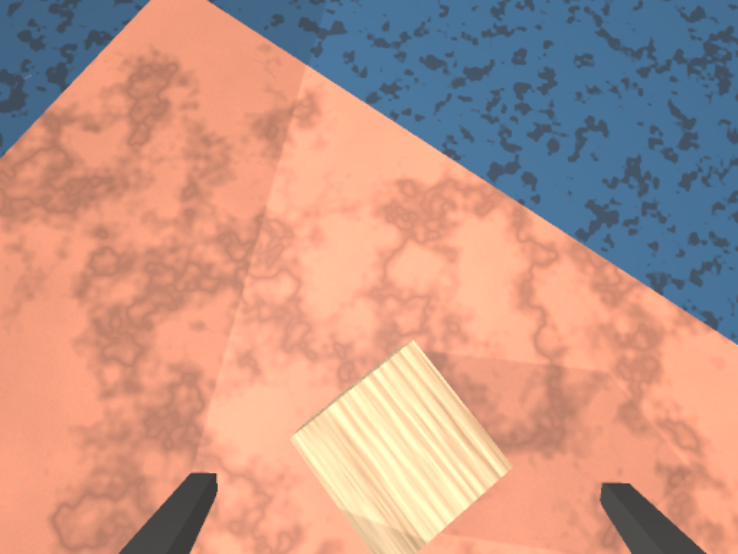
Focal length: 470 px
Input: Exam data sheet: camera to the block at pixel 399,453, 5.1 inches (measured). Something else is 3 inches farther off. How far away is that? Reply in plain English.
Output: That comes to 8.1 inches.
